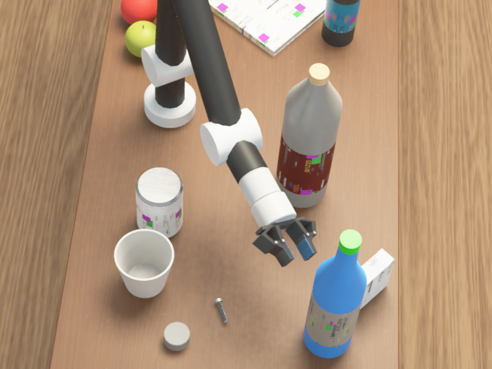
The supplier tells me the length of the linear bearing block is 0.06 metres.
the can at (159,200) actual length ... 0.11 metres
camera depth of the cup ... 1.92 metres
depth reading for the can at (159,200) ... 1.87 metres
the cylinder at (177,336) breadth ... 0.04 metres
